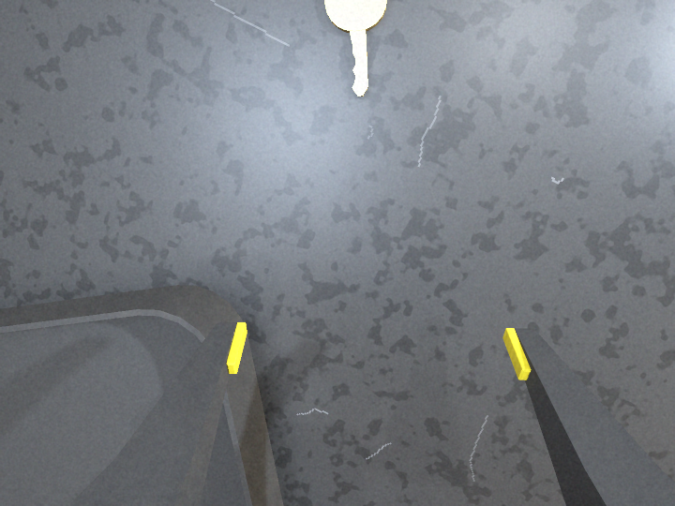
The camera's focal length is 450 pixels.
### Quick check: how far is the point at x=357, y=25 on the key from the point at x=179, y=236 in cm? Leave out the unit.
10.9

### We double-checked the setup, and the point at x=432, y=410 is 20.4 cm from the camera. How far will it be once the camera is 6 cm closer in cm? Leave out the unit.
14.4

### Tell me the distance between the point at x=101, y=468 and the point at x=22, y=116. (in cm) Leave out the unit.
17

